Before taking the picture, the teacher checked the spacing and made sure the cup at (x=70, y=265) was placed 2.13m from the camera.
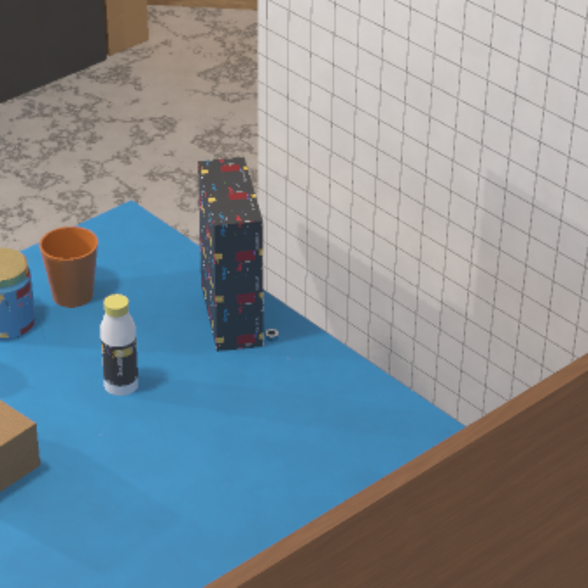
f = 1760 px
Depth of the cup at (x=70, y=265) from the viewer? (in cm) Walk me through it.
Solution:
Depth ~ 213.0 cm (as stated)
No estimate is needed, so the answer is 213.0 cm.
